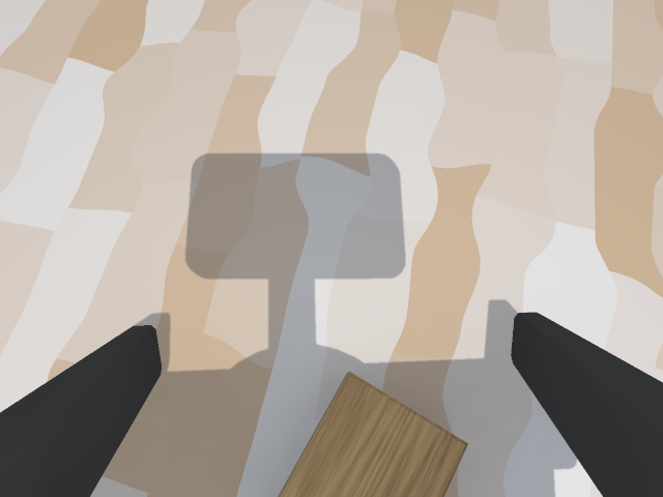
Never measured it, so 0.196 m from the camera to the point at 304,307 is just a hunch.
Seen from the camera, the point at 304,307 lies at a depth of 0.144 m.
